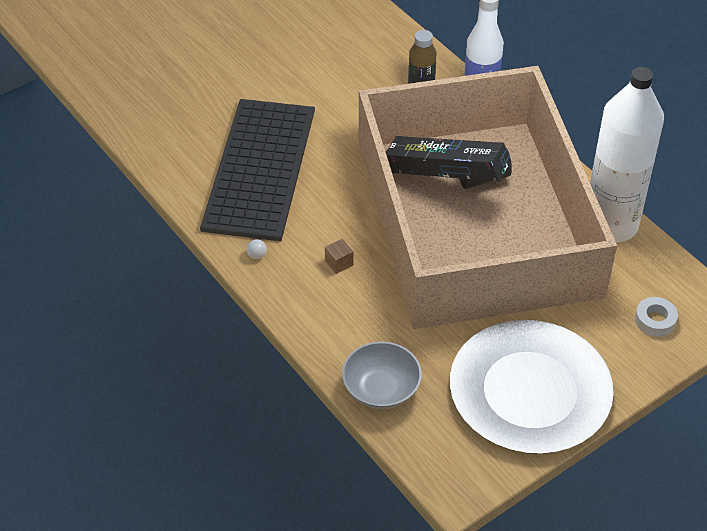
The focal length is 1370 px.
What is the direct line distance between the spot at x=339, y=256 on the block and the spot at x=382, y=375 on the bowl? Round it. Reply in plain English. It comes to 21 centimetres.
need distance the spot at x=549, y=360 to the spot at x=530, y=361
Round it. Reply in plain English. Approximately 3 centimetres.
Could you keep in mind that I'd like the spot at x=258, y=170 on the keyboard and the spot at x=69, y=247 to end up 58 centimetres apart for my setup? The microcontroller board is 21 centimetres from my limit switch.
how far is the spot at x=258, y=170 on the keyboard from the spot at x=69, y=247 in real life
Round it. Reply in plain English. approx 94 centimetres
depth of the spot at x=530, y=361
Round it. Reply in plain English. That's 200 centimetres.
